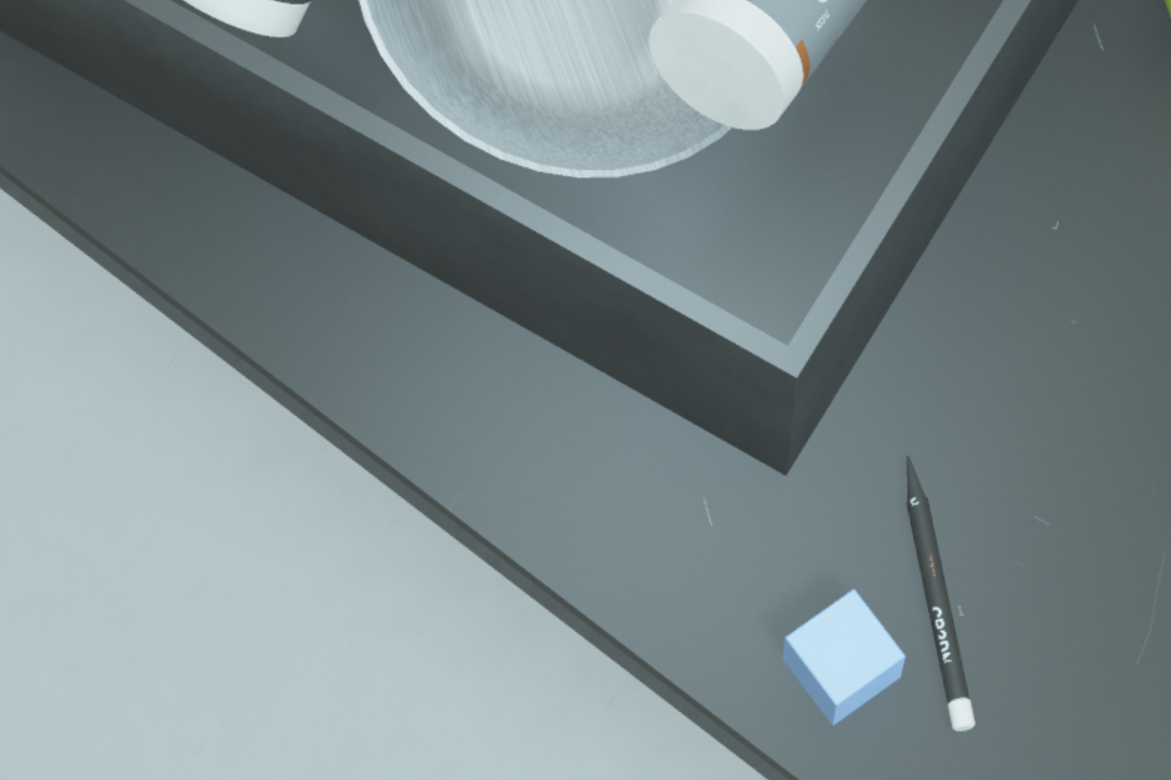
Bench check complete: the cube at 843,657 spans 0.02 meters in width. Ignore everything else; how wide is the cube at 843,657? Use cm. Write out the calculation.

Real size ≈ 2.0 cm (as stated)
There's nothing to calculate: the width is 2.0 cm.
